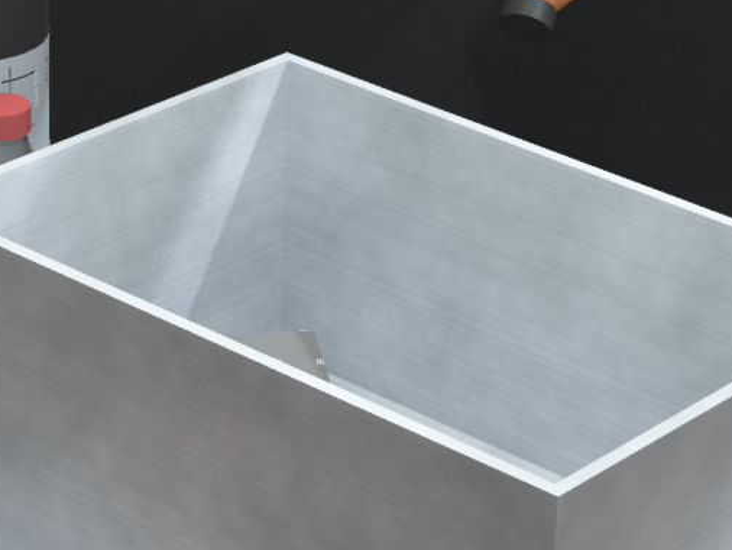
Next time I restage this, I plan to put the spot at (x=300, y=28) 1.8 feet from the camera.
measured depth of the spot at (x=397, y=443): 4.5 feet.
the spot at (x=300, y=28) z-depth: 6.7 feet.
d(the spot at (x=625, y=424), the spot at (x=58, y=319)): 1 foot.
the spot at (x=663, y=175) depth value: 6.6 feet.
